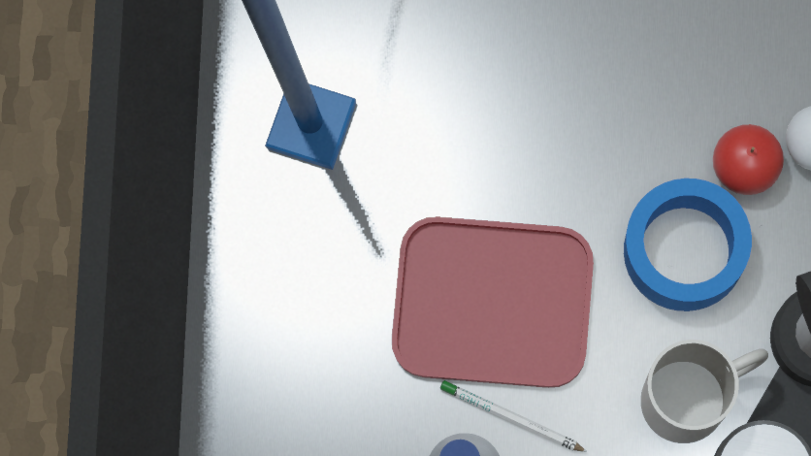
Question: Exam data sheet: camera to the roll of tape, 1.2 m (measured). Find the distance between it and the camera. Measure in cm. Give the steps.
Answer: Distance from the camera = 120.0 cm (given)
Answer: 120.0 cm
